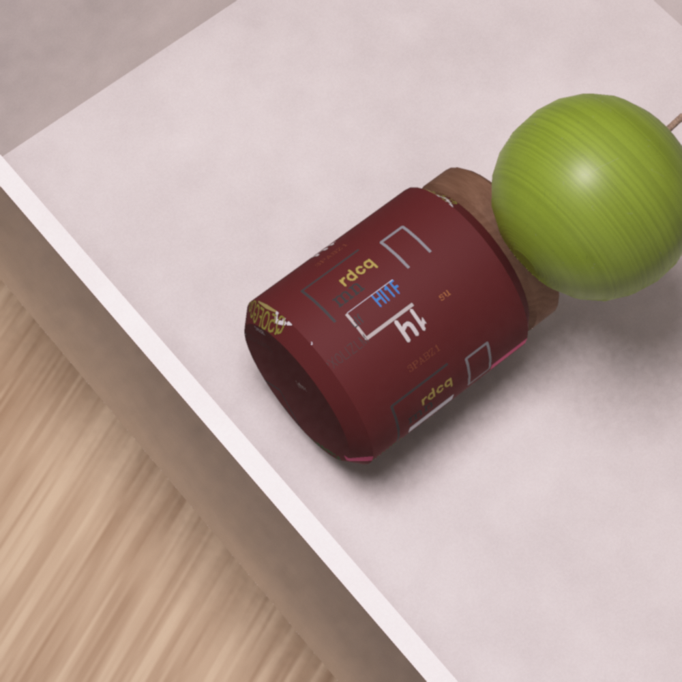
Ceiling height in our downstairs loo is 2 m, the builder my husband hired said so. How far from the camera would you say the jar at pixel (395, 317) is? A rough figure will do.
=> Approx. 0.66 m
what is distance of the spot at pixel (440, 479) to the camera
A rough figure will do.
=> Approx. 0.71 m
